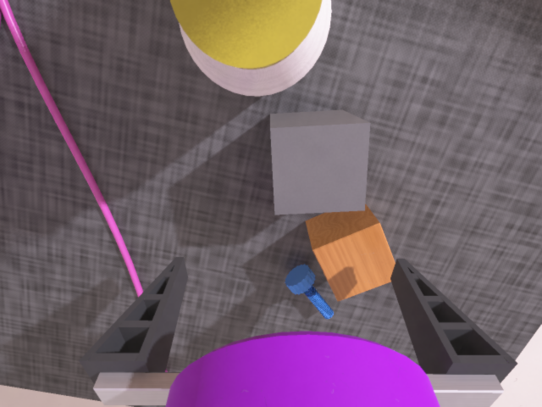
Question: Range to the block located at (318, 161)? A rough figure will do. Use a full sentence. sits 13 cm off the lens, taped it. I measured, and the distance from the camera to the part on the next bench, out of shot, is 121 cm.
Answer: The depth of the block located at (318, 161) is 13 cm.

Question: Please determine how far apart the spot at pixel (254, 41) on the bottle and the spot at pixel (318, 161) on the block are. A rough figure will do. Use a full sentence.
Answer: Taking depth into account, the spot at pixel (254, 41) on the bottle and the spot at pixel (318, 161) on the block are 7 cm apart.

